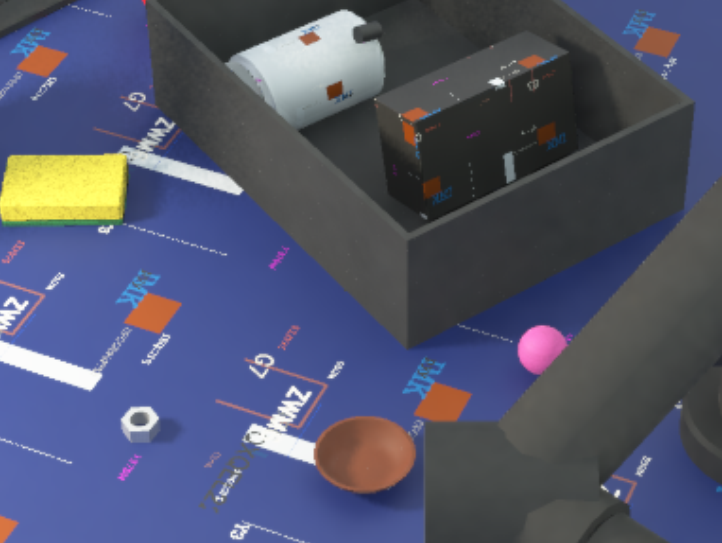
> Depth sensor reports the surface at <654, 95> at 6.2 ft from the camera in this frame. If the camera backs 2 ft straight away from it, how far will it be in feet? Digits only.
8.2
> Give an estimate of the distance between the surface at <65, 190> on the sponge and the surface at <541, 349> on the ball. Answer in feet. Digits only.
1.5
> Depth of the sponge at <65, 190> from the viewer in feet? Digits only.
6.3
